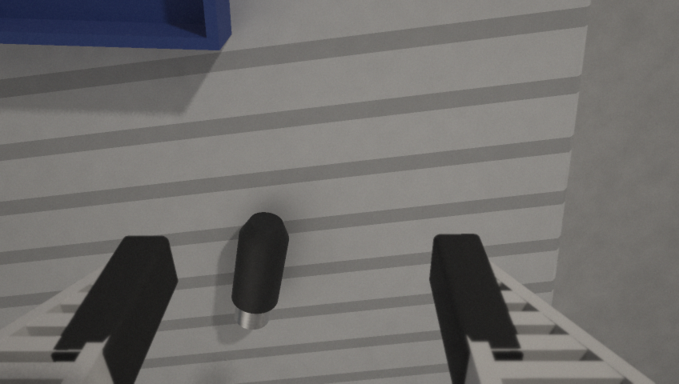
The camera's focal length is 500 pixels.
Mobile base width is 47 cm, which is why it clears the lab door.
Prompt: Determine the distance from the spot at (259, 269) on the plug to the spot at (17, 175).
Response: Somewhere around 10 cm.

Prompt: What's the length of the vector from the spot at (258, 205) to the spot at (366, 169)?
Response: They're about 5 cm apart.

